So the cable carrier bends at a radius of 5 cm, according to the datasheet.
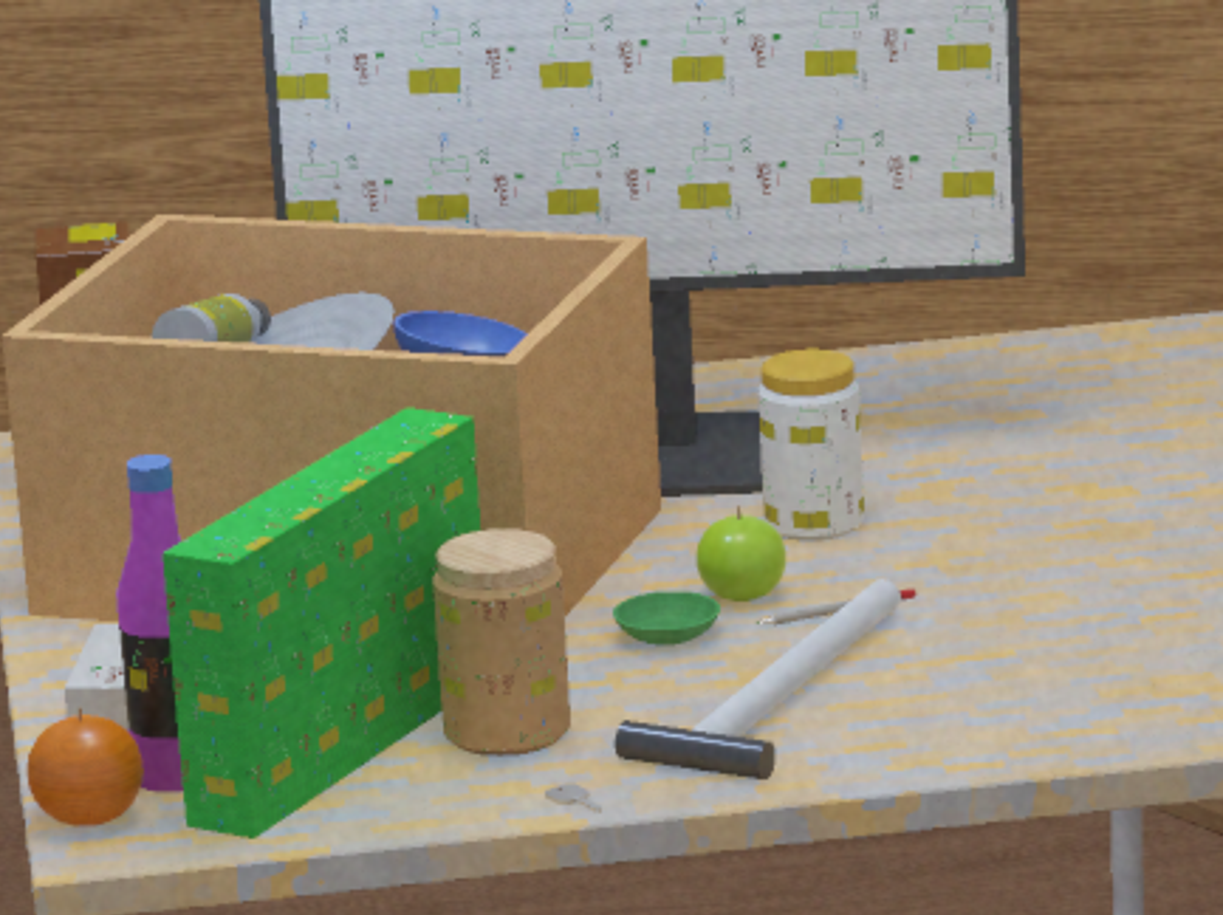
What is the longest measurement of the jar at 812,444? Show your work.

Depth: about 431.1 cm
Edge pixels: (806, 350), (815, 539)
Size in pixels = sqrt((815 - 806)^2 + (539 - 350)^2) = 189 px
Focal length: about 5730 px
Actual size = depth * size in pixels / focal length = 431.1 * 189 / 5730 = 14.2 cm
